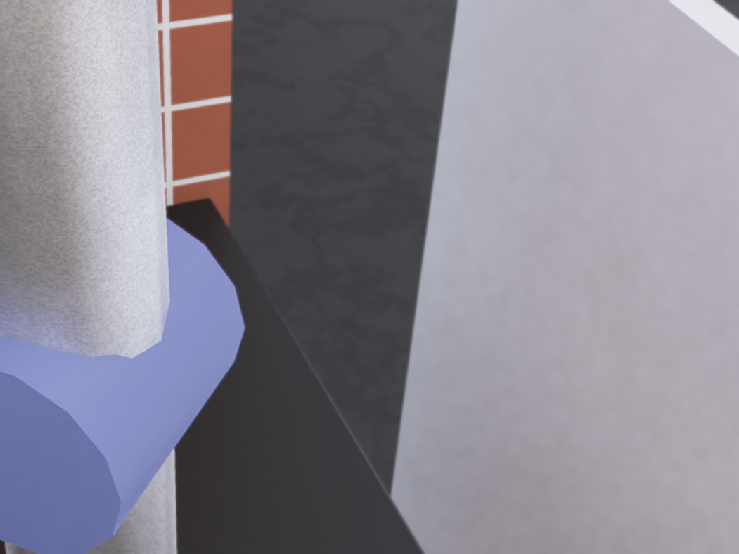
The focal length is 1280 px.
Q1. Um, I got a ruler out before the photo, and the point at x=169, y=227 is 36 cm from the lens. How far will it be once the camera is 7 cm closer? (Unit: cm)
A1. 29 cm

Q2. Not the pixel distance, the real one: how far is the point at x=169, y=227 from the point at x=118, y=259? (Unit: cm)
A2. about 5.3 cm

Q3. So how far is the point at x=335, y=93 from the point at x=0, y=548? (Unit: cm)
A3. about 212.6 cm

